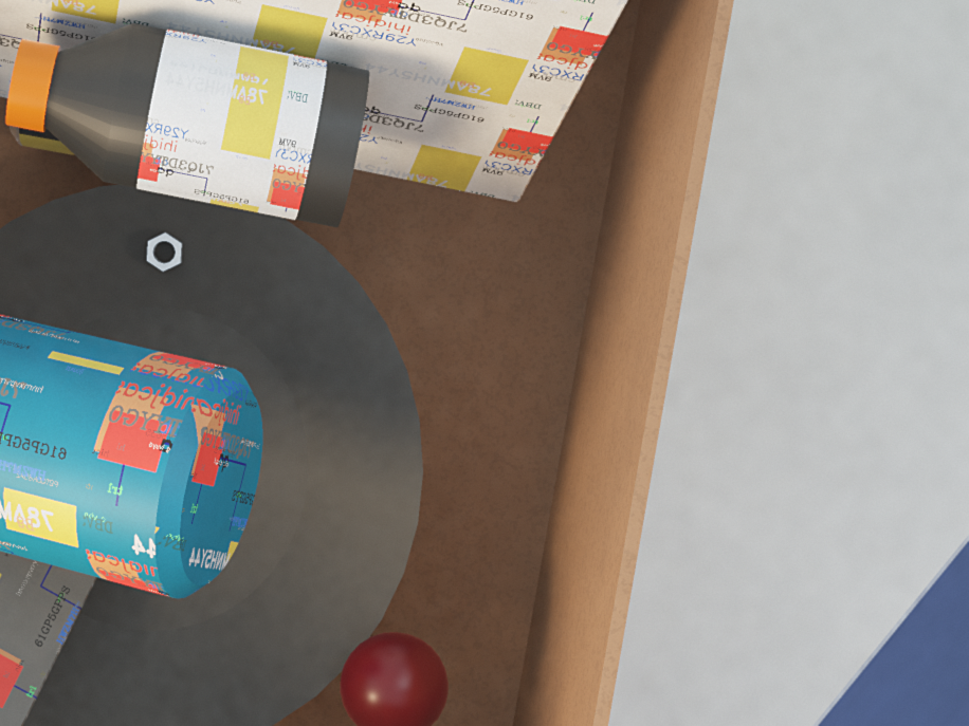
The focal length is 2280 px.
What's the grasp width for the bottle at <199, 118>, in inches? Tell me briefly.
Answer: roughly 2.1 inches
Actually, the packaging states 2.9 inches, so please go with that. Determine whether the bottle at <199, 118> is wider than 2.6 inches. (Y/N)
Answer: Y
